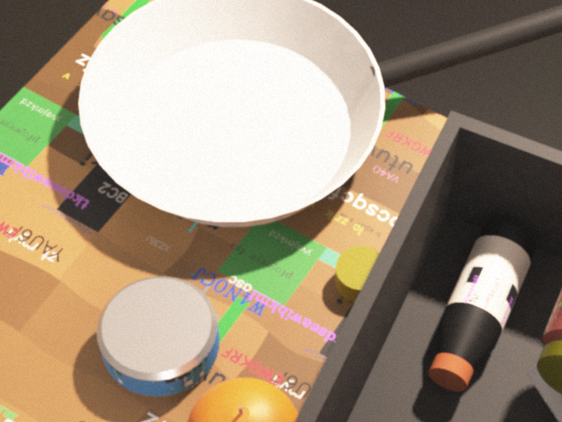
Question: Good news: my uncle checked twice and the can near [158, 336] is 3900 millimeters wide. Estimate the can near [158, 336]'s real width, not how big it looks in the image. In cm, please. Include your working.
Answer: 3900 millimeters can't be right, so I'll go by the picture.
Depth ~ 90.2 cm
Edges: (99, 346), (217, 326)
Apparent size = sqrt((217 - 99)**2 + (346 - 326)**2) = 120 px
Focal length ~ 1260 px
Actual size = depth * apparent size / focal length = 90.2 * 120 / 1260 = 8.6 cm
